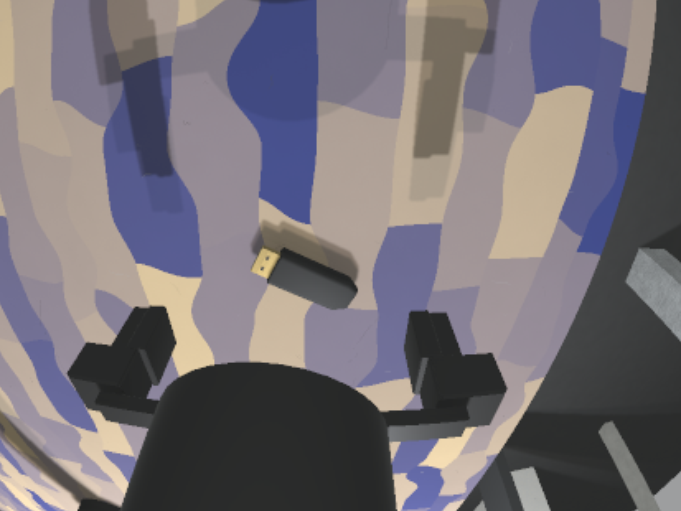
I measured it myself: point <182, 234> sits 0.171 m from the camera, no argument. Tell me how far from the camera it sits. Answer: 0.171 m.
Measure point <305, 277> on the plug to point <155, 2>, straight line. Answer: 0.136 m.
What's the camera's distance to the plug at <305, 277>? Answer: 0.176 m.
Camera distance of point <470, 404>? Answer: 0.114 m.
